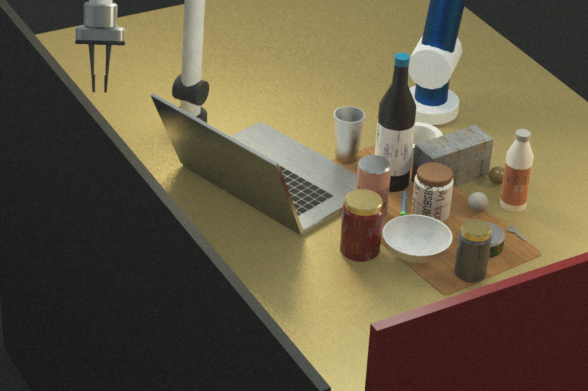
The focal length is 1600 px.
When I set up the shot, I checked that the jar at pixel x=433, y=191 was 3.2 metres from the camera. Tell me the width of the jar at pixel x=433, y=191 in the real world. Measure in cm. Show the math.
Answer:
Depth = 320.0 cm, as given
Opposite edges: (413, 189), (452, 193)
Span in pixels = √((452 - 413)² + (193 - 189)²) = 39 px
Real span = depth · span in pixels / focal length = 320.0 · 39 / 1600 = 7.8 cm
